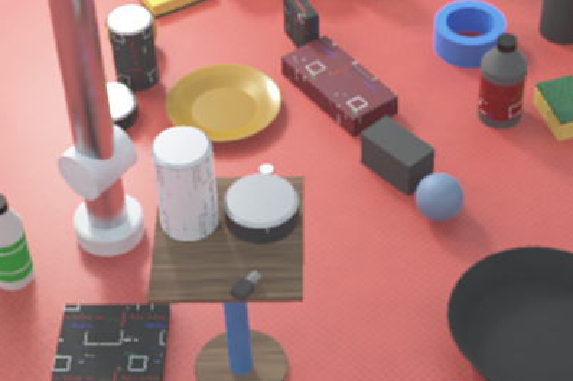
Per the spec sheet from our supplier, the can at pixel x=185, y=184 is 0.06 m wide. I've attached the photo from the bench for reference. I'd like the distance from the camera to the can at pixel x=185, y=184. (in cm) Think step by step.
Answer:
Actual size = 6.0 cm (your figure)
Edge pixels: (156, 187), (213, 180)
Size in pixels = sqrt((213 - 156)**2 + (187 - 180)**2) = 57 px
Focal length ~ 1350 px
Depth = focal length * actual size / size in pixels = 1350 * 6.0 / 57 = 142.1 cm
